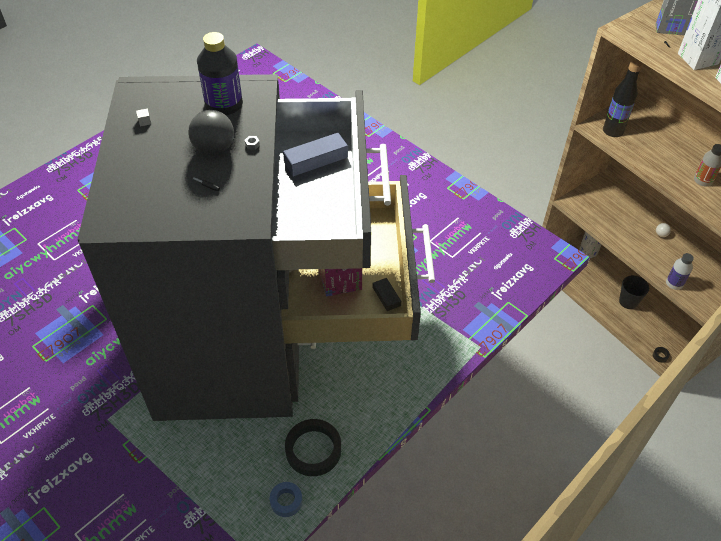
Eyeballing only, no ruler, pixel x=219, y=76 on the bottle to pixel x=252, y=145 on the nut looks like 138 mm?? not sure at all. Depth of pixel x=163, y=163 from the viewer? 1182 mm
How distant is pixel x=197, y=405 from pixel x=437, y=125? 2071 mm
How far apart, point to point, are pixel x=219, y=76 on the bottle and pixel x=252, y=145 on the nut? 114 mm
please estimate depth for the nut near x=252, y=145 1194 mm
